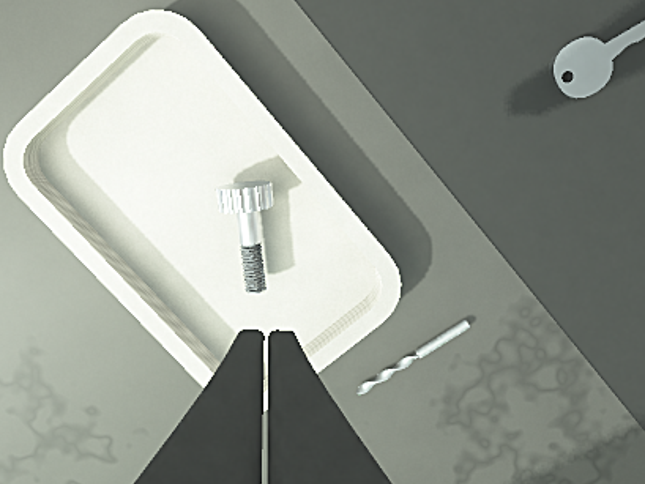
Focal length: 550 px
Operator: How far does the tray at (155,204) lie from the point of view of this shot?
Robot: ~192 mm
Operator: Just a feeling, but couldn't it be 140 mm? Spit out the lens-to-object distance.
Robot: ~192 mm
